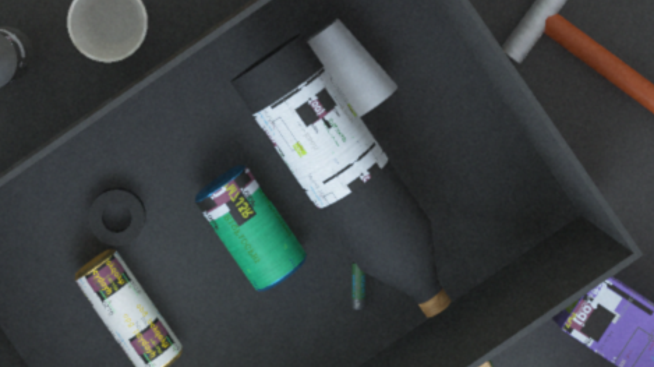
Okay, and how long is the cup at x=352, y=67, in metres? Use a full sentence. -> The span of the cup at x=352, y=67 along its longest direction is 0.09 meters.
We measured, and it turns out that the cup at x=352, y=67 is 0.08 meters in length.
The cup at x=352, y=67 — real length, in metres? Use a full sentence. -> The overall length of the cup at x=352, y=67 works out to 0.08 meters.
